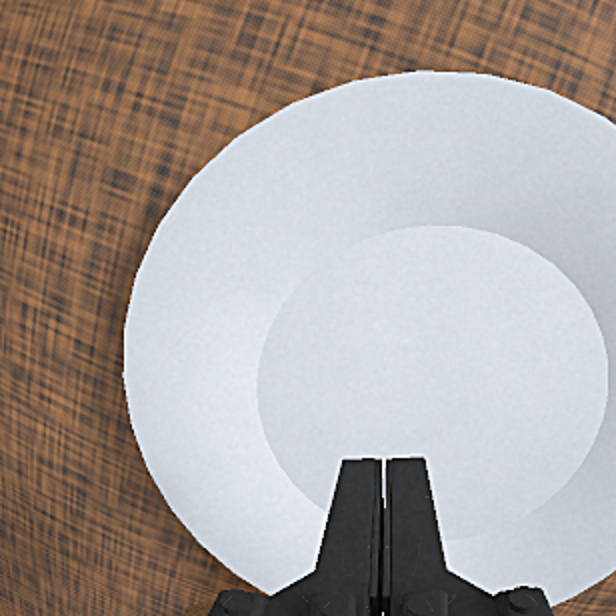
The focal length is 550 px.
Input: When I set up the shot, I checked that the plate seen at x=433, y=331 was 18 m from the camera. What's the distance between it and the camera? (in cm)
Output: That 18 m doesn't fit this picture. I'd estimate 18 cm.
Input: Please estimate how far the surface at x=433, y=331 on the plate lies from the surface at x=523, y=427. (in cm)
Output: 5.1 cm
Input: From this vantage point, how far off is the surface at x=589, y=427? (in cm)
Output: 18.1 cm
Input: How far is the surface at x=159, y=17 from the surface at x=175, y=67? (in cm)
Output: 2 cm
